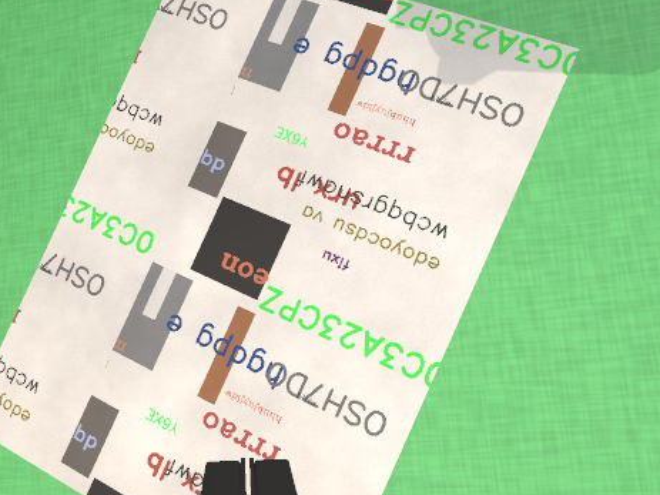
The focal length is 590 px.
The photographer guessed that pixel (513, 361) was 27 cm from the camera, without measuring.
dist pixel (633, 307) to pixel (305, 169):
16 cm.
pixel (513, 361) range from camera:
28 cm.
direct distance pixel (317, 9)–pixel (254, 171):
9 cm.
